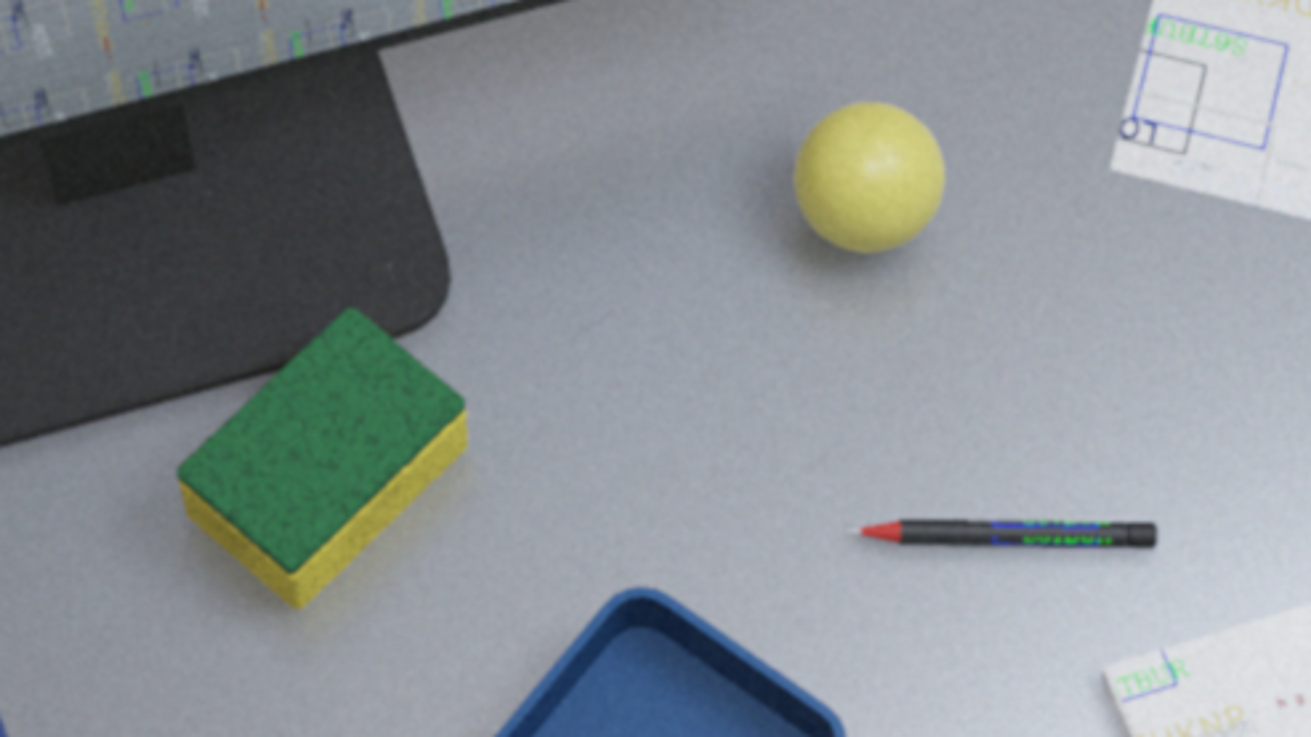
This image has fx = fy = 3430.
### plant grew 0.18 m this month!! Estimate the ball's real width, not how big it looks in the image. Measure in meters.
0.05

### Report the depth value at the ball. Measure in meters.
1.27

